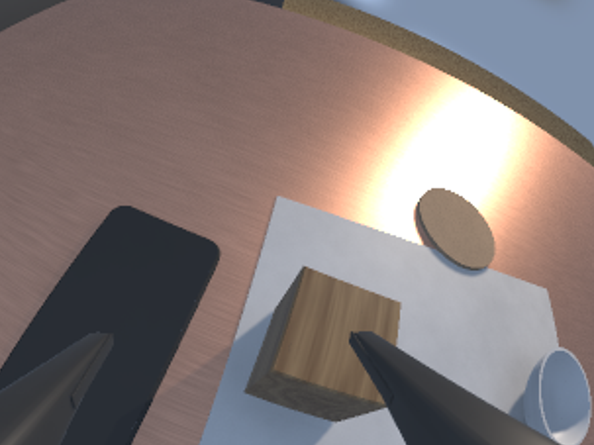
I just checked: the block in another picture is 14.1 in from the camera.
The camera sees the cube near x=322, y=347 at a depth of 5.4 in.
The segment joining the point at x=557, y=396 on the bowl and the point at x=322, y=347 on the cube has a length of 9.7 in.
